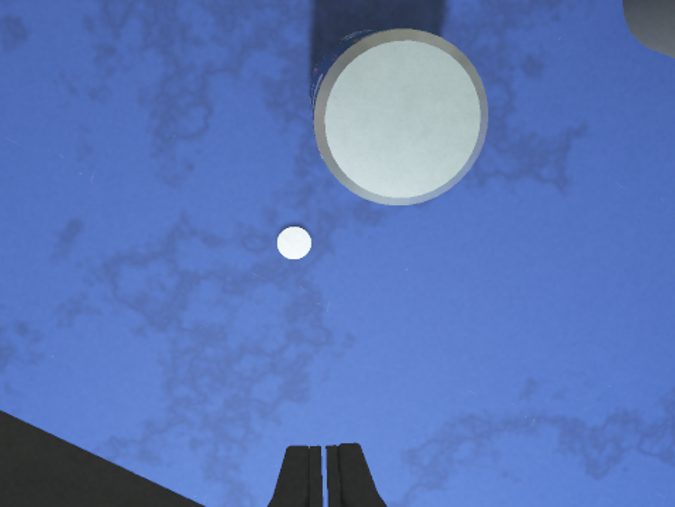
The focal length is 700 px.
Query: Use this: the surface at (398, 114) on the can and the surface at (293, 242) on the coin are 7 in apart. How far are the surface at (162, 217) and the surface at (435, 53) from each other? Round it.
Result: 9 in
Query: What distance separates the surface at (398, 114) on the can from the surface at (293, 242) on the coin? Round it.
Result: 7 in
